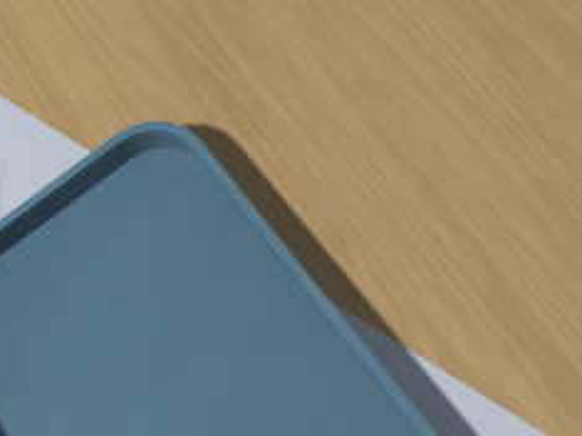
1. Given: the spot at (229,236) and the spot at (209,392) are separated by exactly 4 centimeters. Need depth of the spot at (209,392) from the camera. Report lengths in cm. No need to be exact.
23 centimeters.
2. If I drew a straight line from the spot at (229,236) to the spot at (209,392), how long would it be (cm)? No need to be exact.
You said it's 4 centimeters.
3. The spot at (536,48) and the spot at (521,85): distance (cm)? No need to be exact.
1 centimeter
